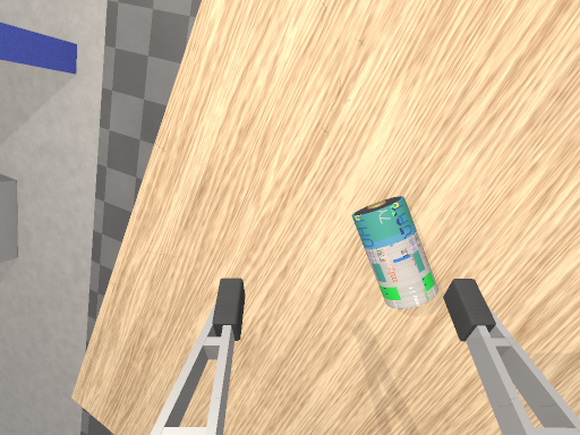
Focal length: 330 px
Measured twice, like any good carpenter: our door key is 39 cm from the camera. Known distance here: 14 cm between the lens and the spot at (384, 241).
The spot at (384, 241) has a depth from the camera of 14 cm.
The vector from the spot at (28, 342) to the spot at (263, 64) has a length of 183.1 cm.
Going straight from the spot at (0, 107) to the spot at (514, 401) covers 163.2 cm.
